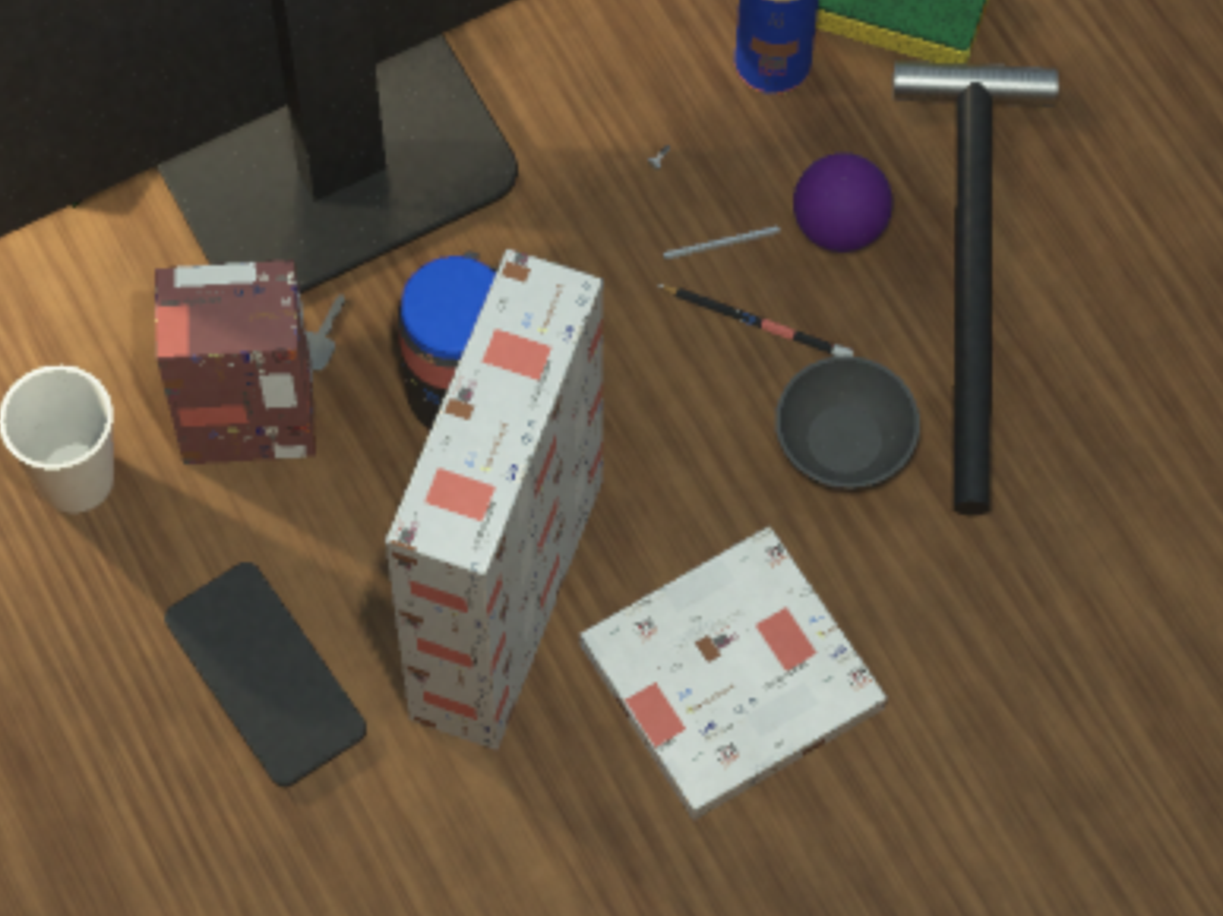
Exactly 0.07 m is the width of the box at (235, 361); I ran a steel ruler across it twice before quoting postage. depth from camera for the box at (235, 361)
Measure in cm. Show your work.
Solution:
Physical size ~ 7.0 cm (from the question)
Edges: (160, 367), (308, 357)
Size in pixels = sqrt((308 - 160)**2 + (367 - 357)**2) = 148 px
Focal length ~ 3620 px
Distance = focal length * physical size / size in pixels = 3620 * 7.0 / 148 = 171.2 cm
